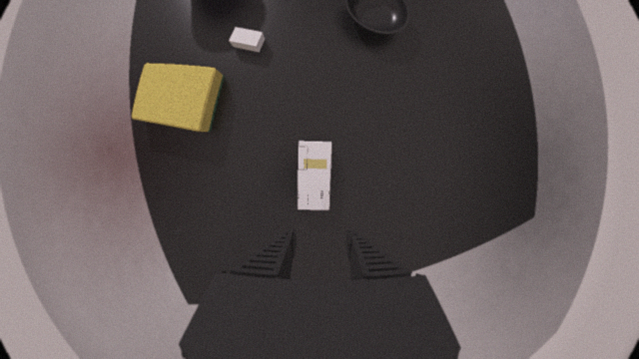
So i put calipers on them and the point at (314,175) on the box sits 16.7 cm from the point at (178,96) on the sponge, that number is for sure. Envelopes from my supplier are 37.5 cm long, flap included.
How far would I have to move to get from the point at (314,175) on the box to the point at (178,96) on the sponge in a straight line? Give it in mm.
167 mm.
